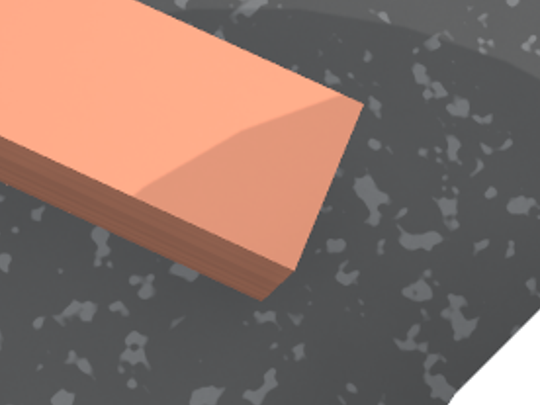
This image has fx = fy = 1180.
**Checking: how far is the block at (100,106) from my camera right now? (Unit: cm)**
Approximately 17.9 centimetres.

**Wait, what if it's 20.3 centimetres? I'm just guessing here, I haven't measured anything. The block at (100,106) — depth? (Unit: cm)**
Roughly 17.9 centimetres.

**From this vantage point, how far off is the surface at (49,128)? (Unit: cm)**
That's 17.6 centimetres.

